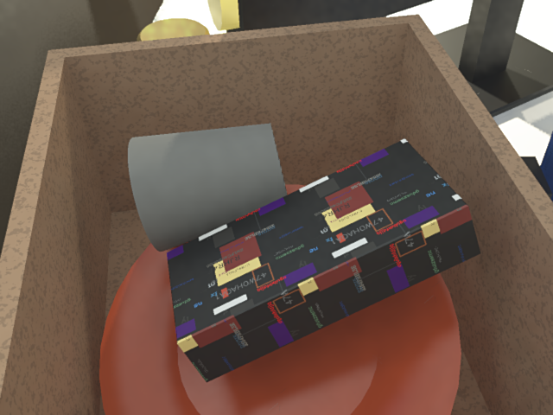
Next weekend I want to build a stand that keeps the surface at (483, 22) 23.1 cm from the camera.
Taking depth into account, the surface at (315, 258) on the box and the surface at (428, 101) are 19.7 cm apart.
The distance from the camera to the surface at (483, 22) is 66.2 cm.
